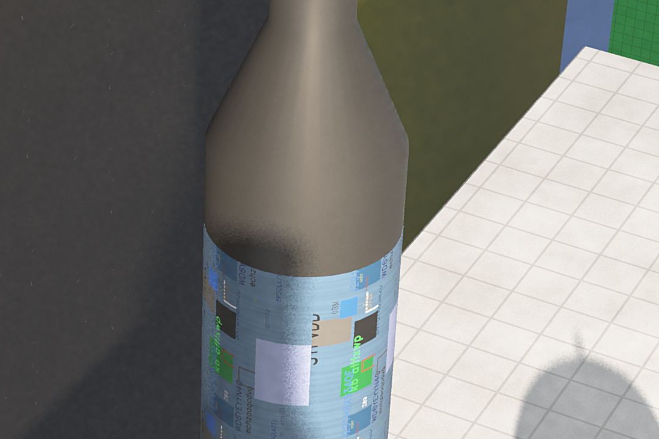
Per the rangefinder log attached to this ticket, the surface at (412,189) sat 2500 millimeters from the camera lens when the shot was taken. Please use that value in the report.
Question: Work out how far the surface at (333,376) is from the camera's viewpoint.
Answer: 928 millimeters

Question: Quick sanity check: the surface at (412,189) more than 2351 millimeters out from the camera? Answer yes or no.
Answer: yes

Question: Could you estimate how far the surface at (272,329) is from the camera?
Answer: 914 millimeters

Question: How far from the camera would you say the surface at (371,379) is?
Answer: 943 millimeters

